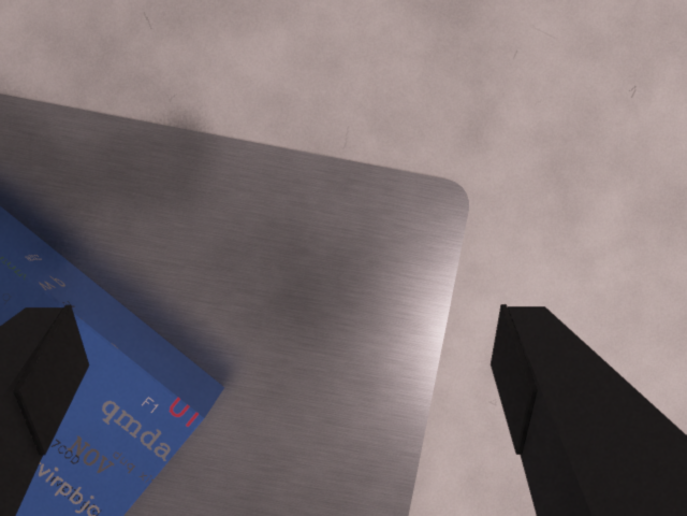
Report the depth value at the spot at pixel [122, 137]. About 0.291m
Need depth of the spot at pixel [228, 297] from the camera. About 0.296m
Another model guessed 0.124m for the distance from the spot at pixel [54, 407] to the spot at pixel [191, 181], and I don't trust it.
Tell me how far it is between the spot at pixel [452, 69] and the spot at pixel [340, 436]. About 0.184m
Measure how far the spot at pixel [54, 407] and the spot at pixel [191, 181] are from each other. About 0.202m
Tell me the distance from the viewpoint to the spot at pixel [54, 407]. About 0.101m
